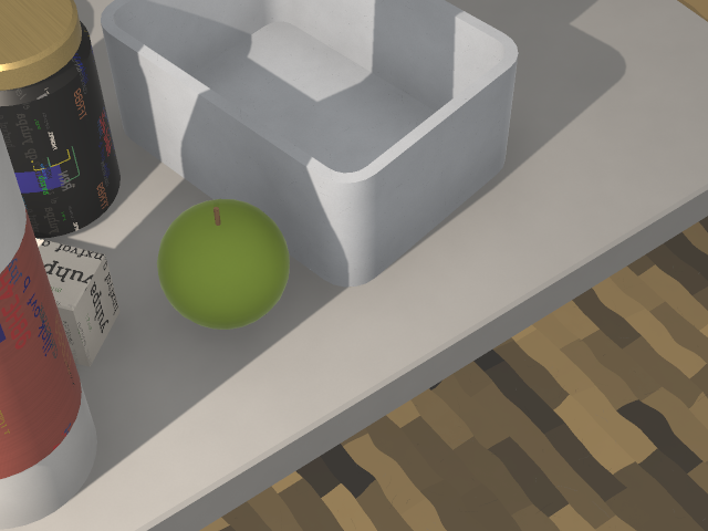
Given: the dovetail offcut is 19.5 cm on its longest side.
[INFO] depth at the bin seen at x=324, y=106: 69 cm
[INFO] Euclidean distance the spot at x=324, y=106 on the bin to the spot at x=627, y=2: 20.7 cm
